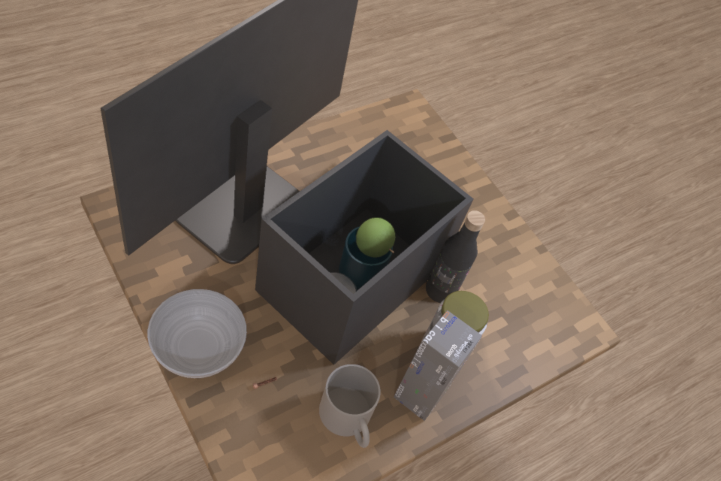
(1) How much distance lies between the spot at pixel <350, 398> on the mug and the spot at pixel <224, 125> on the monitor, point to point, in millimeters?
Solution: 494
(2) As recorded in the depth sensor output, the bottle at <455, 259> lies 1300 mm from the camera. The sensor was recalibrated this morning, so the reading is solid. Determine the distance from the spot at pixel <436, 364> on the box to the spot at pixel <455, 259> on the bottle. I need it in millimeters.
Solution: 234
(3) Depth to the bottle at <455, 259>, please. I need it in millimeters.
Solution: 1300
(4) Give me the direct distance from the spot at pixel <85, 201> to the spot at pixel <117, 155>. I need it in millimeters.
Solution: 440
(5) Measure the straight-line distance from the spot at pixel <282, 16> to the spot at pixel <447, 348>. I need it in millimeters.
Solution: 566
